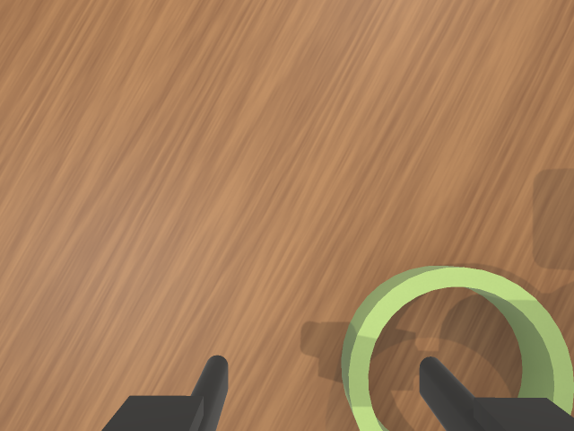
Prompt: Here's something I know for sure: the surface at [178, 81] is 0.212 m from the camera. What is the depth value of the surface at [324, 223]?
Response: Approx. 0.206 m.

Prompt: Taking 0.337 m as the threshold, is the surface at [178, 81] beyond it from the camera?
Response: No.

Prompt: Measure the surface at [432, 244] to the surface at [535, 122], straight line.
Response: Approx. 0.079 m.

